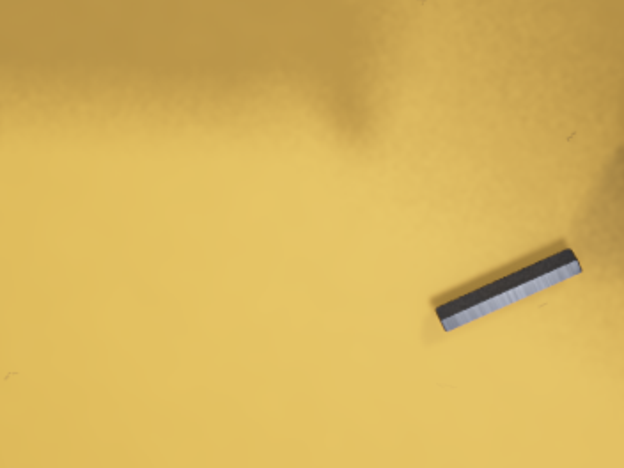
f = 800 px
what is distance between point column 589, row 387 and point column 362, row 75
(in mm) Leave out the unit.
132
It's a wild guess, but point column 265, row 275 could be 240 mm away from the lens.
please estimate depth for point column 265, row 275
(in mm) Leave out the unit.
249
